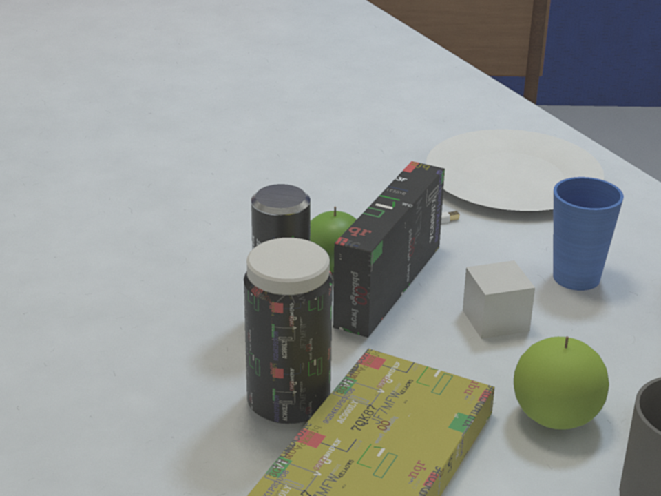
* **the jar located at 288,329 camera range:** 0.955 meters
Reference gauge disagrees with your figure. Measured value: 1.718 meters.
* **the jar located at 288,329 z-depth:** 1.718 meters
